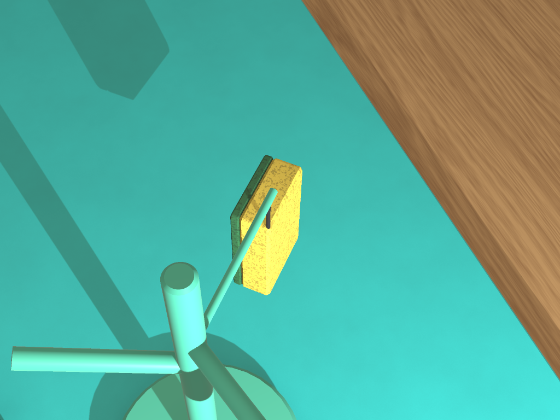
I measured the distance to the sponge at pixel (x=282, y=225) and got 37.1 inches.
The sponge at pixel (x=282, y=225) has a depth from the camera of 37.1 inches.
